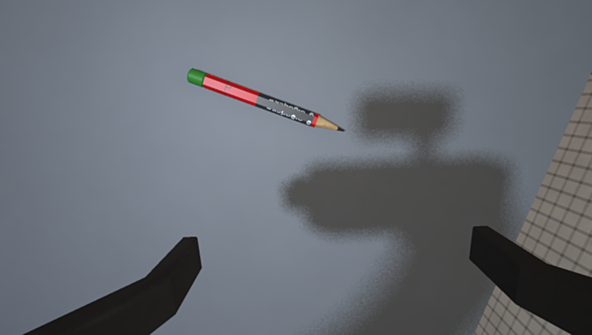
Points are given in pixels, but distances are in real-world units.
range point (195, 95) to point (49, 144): 124 mm.
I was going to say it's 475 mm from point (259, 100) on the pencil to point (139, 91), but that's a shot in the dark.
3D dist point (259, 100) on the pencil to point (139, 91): 93 mm.
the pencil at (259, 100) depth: 211 mm.
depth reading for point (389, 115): 224 mm.
